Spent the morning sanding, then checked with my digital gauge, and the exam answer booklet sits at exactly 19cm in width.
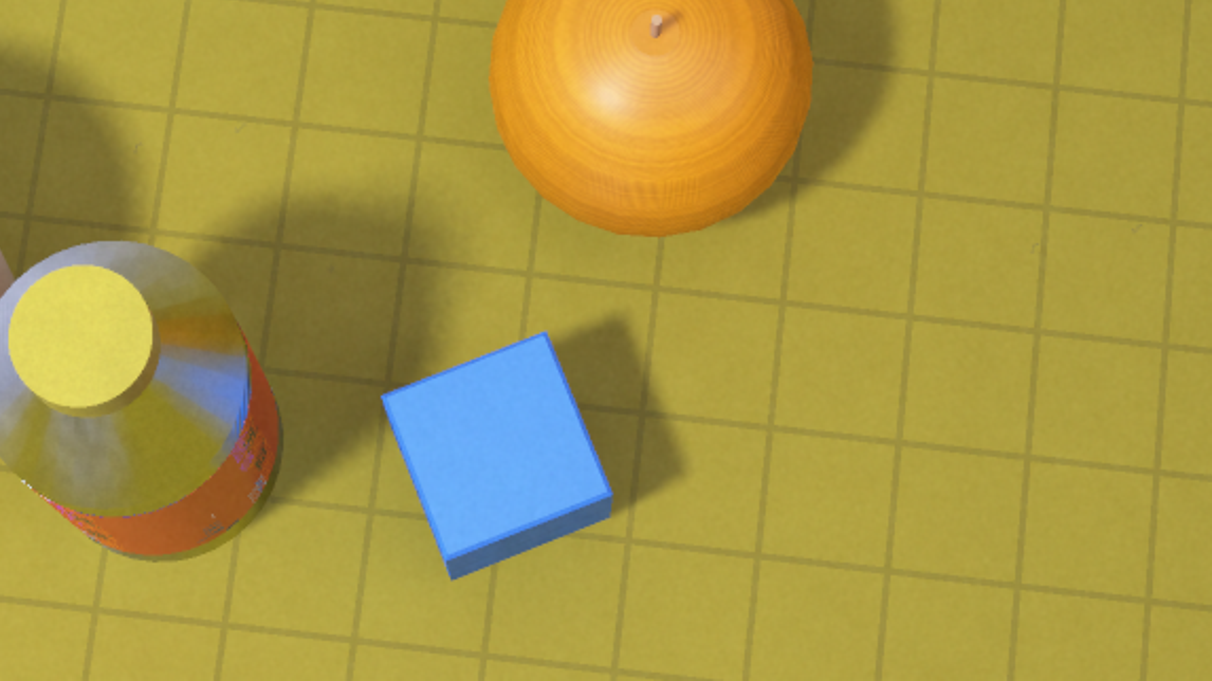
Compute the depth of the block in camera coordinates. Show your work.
Real size ≈ 4.3 cm
Opposite edges: (414, 489), (581, 422)
Apparent size = √((581 − 414)² + (489 − 422)²) = 180 px
Focal length ≈ 3010 px
Depth = focal length × real size ÷ apparent size = 3010 × 4.3 ÷ 180 = 71.9 cm
